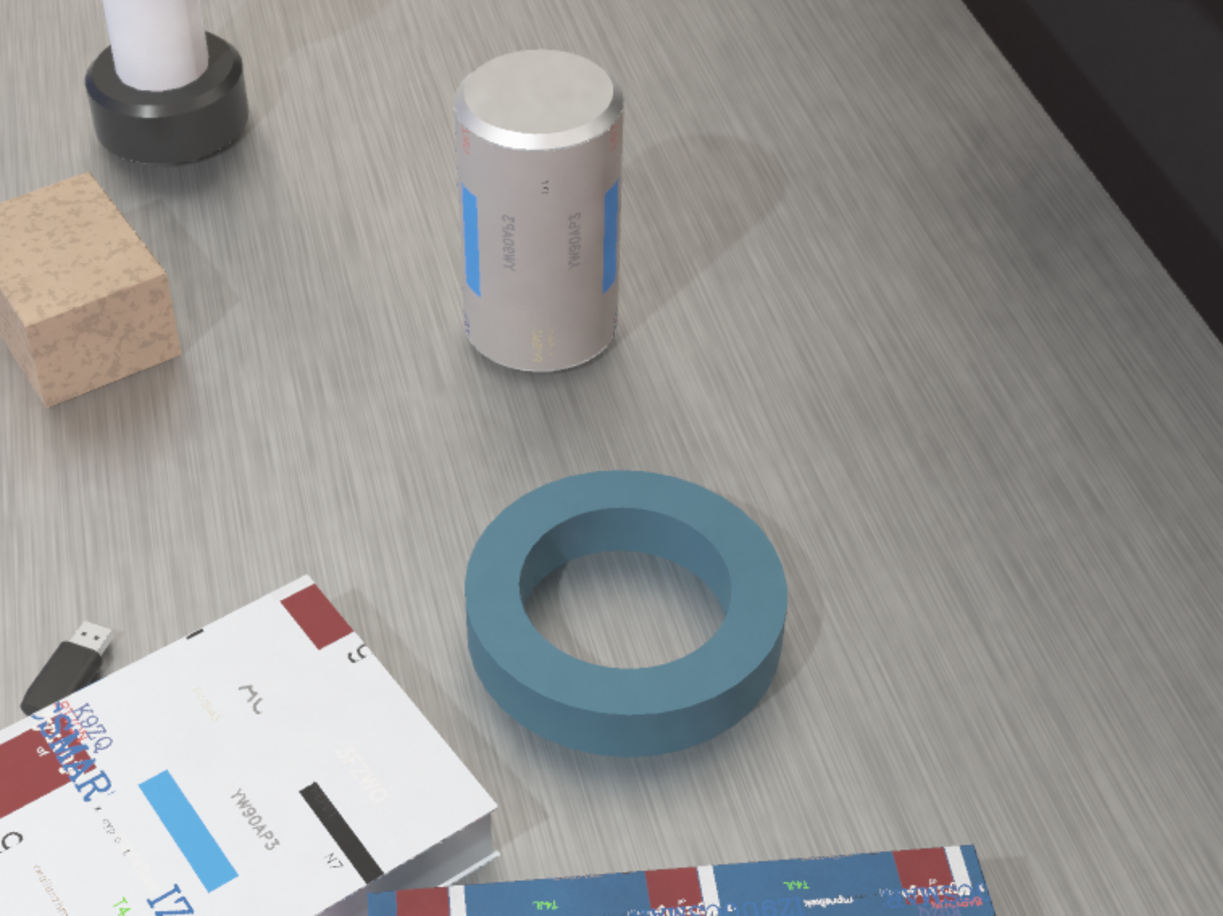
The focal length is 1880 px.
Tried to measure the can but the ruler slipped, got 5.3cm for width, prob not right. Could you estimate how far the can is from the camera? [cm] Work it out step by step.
Actual span ~ 6.4 cm
Opposite edges: (459, 211), (620, 211)
Apparent span = 620 - 459 = 161 px
Depth = focal length * actual span / apparent span = 1880 * 6.4 / 161 = 74.7 cm
